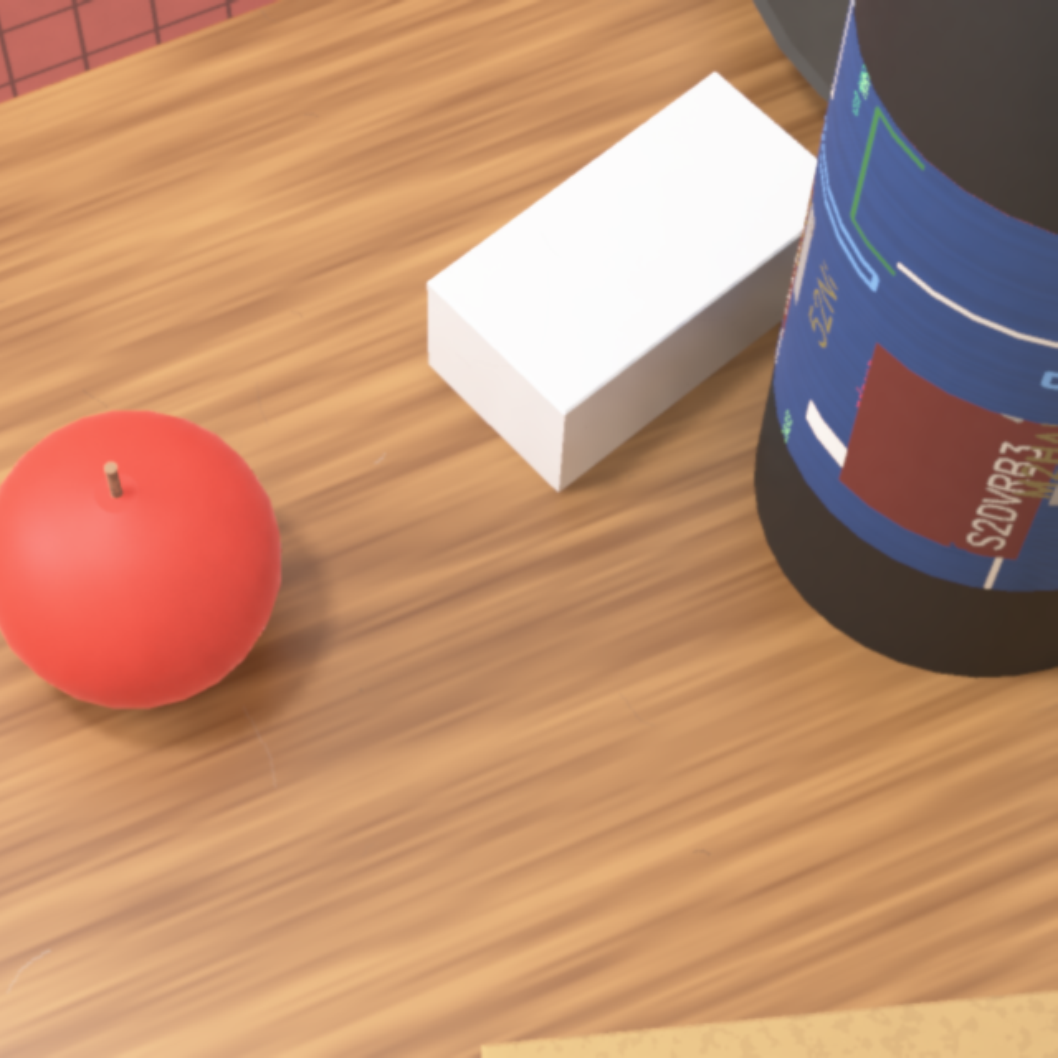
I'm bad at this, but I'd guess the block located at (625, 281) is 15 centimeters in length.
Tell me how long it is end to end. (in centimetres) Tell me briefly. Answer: I'd put the block located at (625, 281) at 8.8 centimeters.
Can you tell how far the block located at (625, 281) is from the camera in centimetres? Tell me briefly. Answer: Looks like 53.8 centimeters.
